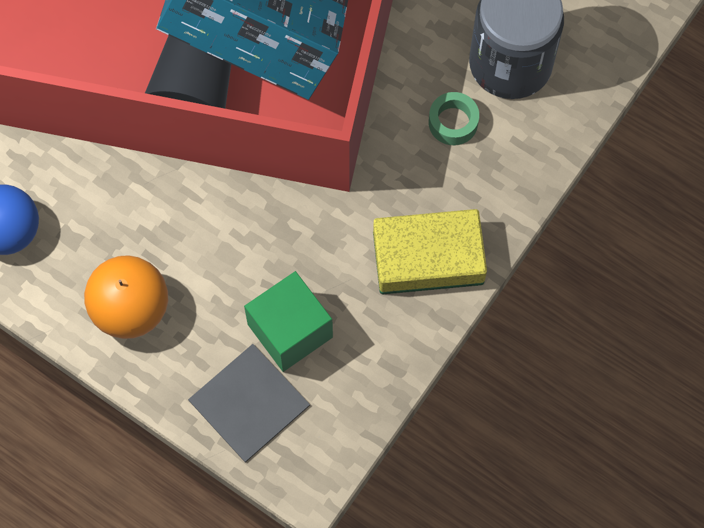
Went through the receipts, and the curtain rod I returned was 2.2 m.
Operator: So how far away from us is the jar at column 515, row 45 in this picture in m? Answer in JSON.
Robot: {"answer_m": 1.53}
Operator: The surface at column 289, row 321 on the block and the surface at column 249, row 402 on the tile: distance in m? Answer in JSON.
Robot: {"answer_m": 0.09}
